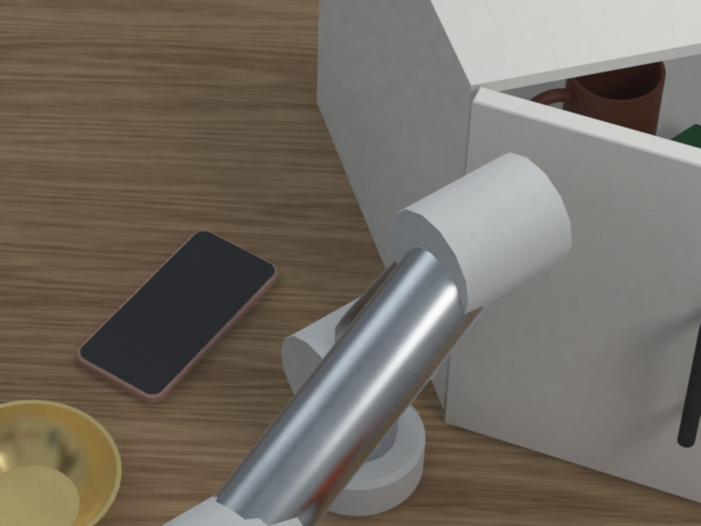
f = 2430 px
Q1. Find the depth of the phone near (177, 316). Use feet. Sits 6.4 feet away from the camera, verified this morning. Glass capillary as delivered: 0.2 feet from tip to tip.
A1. 6.4 feet.

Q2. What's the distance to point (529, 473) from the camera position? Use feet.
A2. 6.1 feet.

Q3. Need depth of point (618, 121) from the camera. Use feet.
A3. 6.6 feet.

